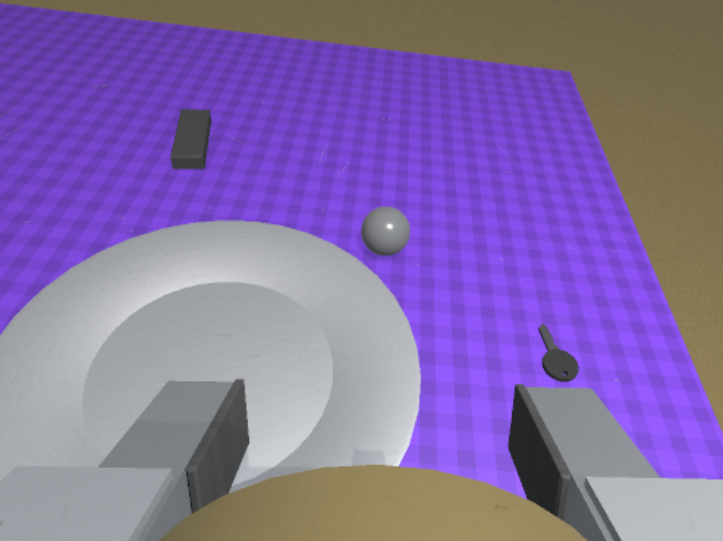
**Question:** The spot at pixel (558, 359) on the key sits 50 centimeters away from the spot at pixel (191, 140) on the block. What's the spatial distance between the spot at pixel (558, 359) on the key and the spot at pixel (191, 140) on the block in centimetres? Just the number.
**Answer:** 50

